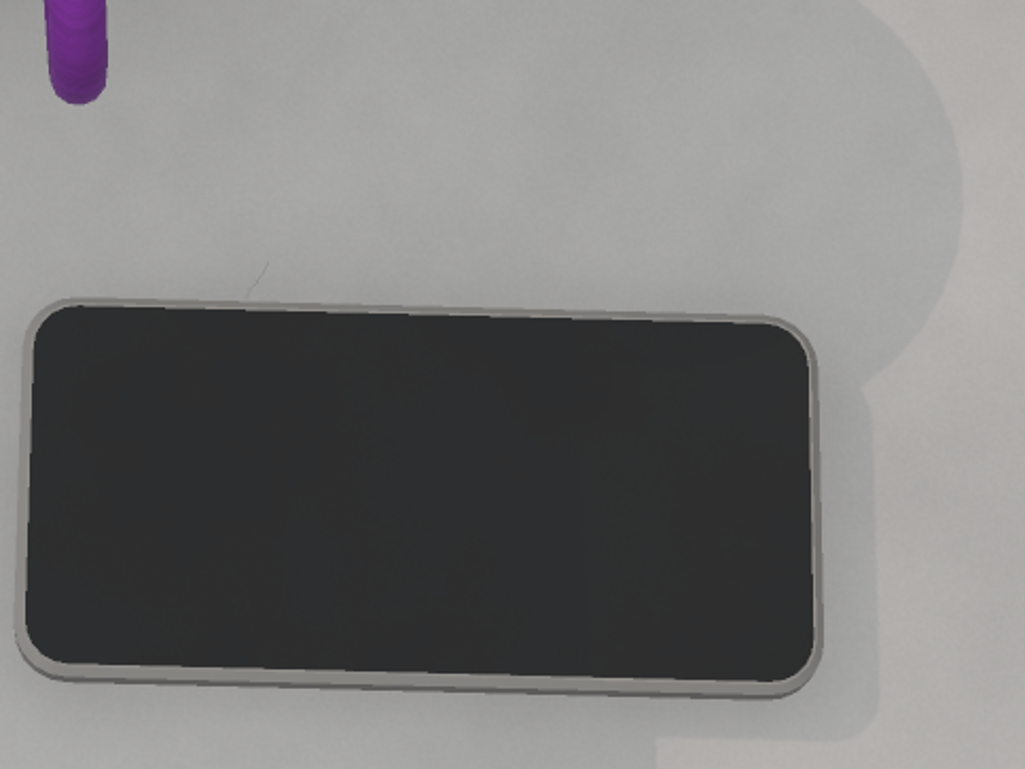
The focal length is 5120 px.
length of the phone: 14.1cm
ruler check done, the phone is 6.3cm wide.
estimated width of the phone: 6.3cm
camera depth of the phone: 83.2cm
